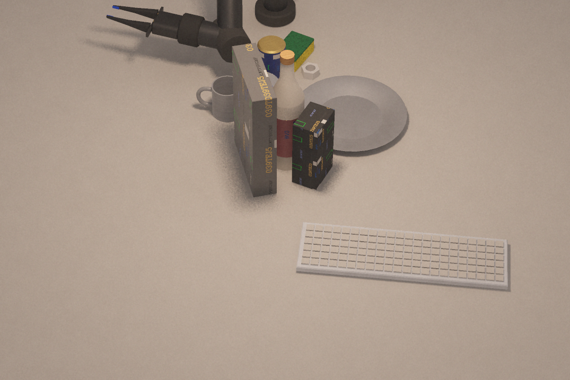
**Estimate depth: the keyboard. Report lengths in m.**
2.75 m

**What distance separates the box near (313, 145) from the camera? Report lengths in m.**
2.81 m

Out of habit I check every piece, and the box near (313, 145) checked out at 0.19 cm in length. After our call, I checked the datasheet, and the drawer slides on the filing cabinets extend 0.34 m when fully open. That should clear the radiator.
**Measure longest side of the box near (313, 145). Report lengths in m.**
I think there's been a mix-up: it looks like 0.19 m, not 0.19 cm.

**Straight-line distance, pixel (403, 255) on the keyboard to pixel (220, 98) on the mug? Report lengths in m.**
0.58 m

